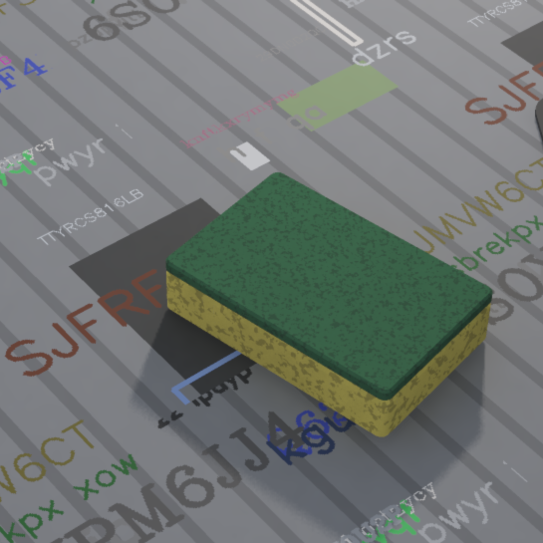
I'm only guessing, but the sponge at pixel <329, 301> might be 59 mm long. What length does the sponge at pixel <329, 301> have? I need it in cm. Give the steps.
Distance from the camera ≈ 69.5 cm
Opposite edges: (208, 224), (450, 372)
Apparent size = sqrt((450 - 208)^2 + (372 - 224)^2) = 284 px
Focal length ≈ 1750 px
Physical size = distance from the camera * apparent size / focal length = 69.5 * 284 / 1750 = 11.3 cm
